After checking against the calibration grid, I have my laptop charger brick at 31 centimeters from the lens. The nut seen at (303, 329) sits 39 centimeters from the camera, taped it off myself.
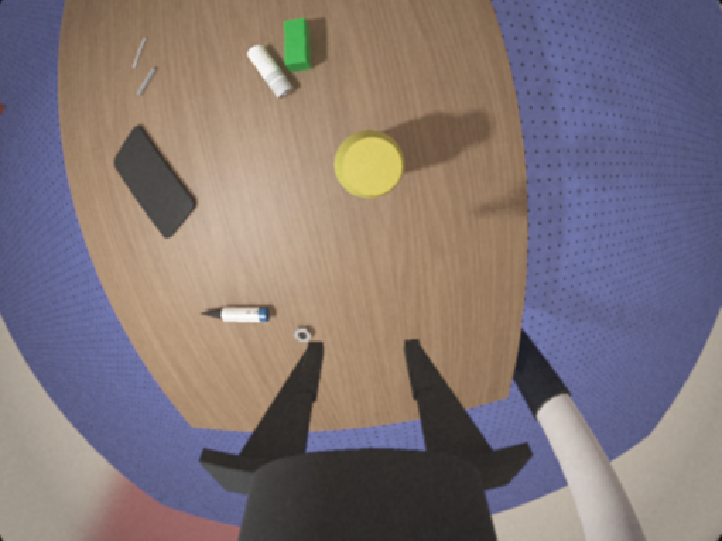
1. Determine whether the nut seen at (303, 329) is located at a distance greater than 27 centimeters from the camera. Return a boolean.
true
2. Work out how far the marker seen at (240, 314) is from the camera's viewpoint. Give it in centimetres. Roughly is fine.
37 centimeters
